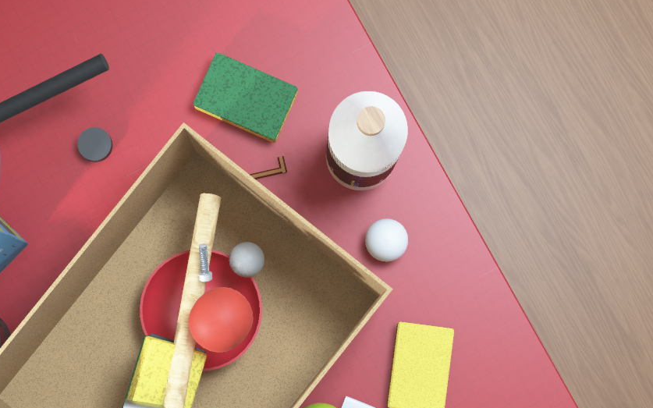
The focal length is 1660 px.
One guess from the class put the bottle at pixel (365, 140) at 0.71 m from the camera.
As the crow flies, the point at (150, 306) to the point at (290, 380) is 0.2 m.
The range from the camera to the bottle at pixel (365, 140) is 1.8 m.
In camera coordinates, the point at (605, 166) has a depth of 2.84 m.
